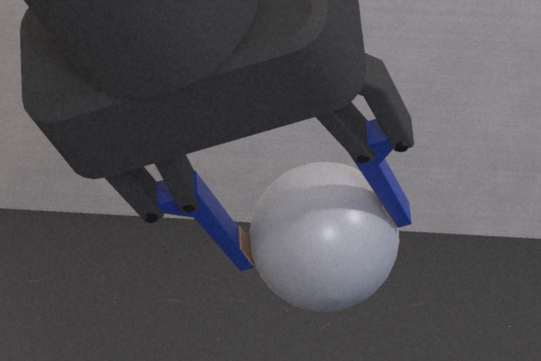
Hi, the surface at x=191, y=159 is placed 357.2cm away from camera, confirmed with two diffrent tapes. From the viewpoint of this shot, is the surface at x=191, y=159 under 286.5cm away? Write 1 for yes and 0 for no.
0
